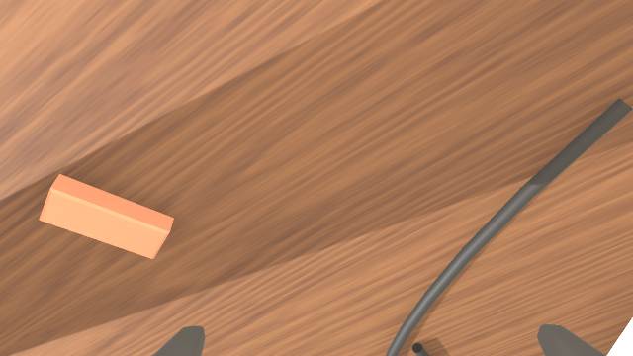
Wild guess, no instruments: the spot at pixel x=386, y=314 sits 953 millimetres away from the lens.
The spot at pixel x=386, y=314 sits 241 millimetres from the camera.
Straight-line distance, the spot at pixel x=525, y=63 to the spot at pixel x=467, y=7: 31 millimetres.
